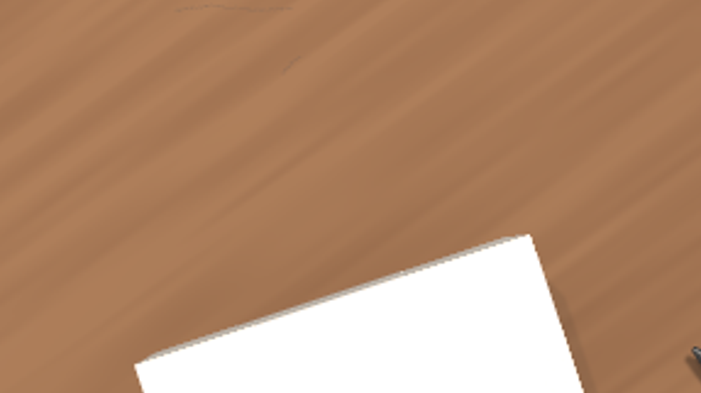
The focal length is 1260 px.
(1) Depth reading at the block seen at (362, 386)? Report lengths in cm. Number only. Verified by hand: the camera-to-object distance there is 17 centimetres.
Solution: 17
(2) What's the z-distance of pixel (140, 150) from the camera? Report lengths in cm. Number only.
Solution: 19.3
